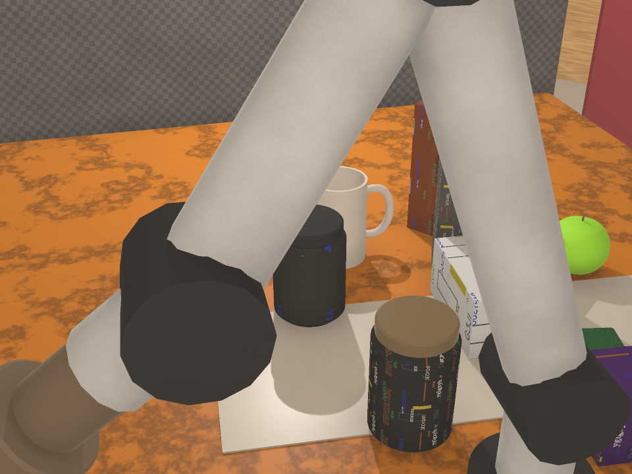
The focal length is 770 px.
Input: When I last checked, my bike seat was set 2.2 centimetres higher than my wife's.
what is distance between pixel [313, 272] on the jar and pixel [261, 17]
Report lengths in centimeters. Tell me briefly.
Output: About 63.9 centimetres, straight-line.
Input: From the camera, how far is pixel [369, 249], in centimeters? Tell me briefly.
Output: Approximately 98.7 centimetres.
